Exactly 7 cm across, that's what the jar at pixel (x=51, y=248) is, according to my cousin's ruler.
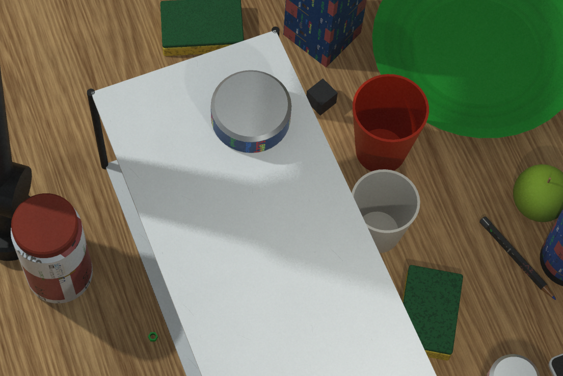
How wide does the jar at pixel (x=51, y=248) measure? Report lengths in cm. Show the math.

True size ≈ 7.0 cm (your figure)
There's nothing to calculate: the width is 7.0 cm.
